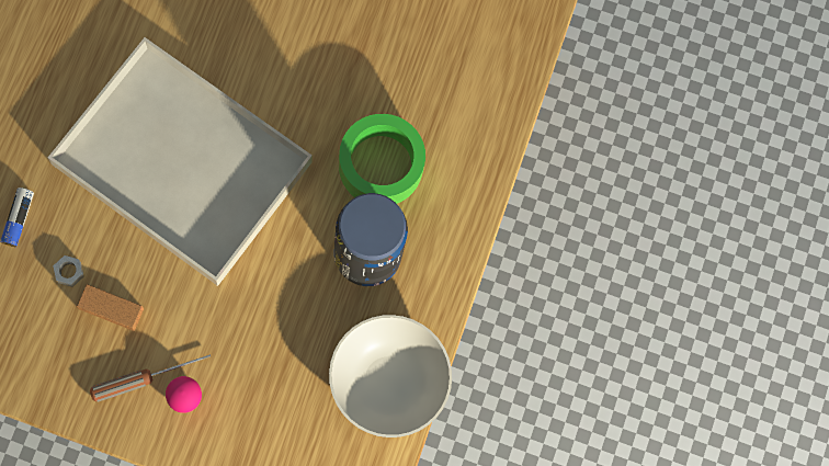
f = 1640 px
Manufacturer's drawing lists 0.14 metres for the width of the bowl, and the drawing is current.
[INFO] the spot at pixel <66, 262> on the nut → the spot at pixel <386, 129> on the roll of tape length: 0.41 metres
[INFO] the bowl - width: 0.14 metres
